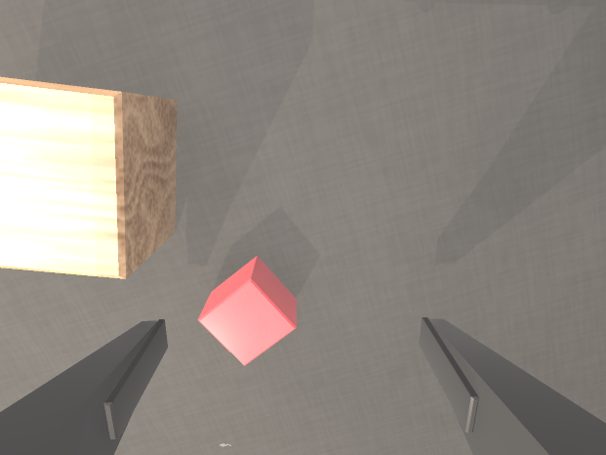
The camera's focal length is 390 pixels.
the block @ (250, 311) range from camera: 127mm.
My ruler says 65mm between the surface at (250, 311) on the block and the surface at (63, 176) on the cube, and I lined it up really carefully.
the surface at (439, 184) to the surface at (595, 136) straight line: 56mm.
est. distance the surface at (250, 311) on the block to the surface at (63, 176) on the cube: 65mm.
